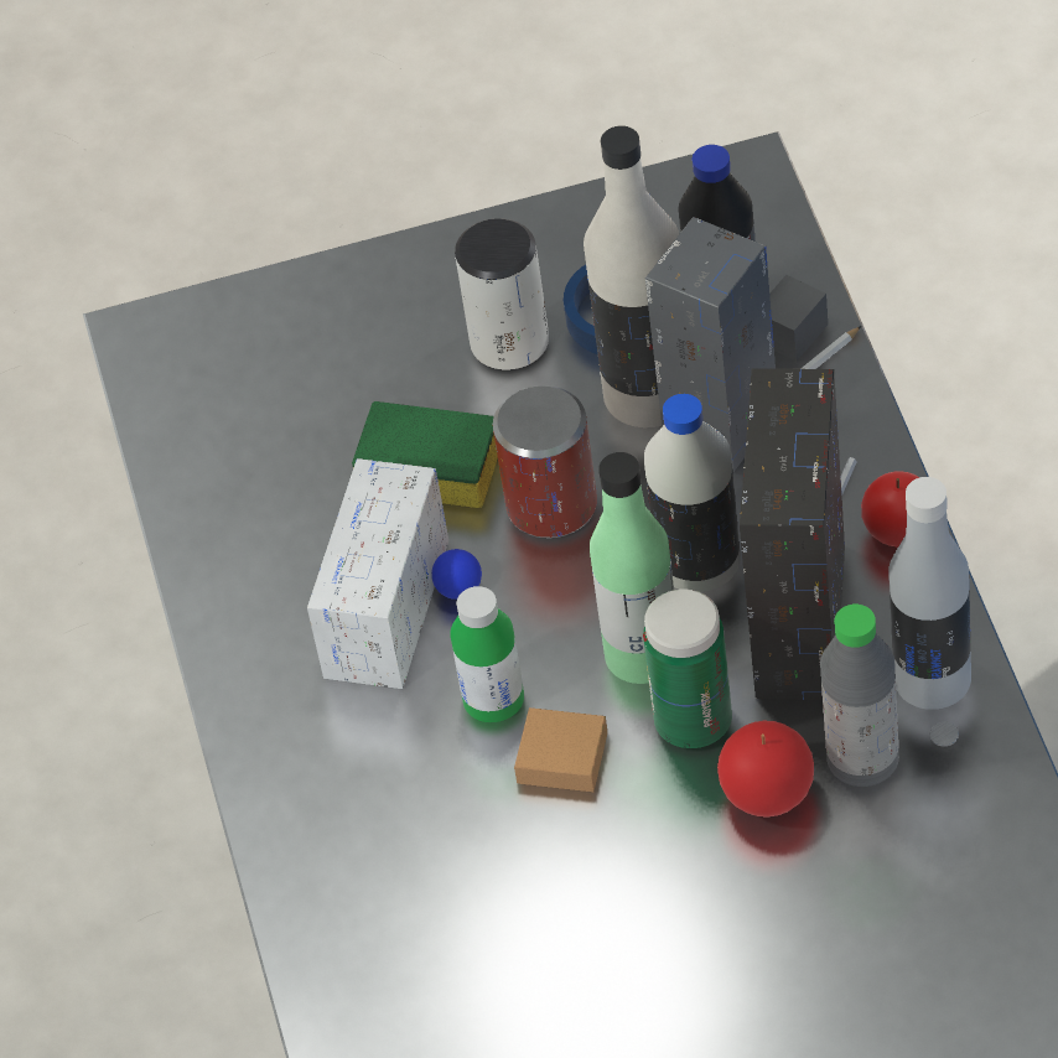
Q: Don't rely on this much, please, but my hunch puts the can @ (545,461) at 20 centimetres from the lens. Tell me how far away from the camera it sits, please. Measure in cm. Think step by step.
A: Real span ≈ 12.5 cm
Edges: (533, 387), (558, 536)
Span in pixels = √((558 − 533)² + (536 − 387)²) = 151 px
Focal length ≈ 4100 px
Depth = focal length × real span / span in pixels = 4100 × 12.5 / 151 = 339.4 cm
